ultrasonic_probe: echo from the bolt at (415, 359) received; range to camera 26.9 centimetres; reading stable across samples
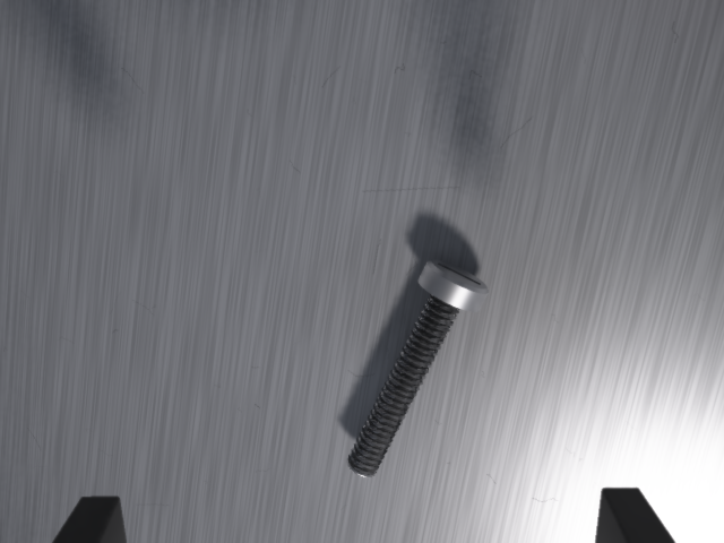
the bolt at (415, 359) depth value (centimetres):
26.9
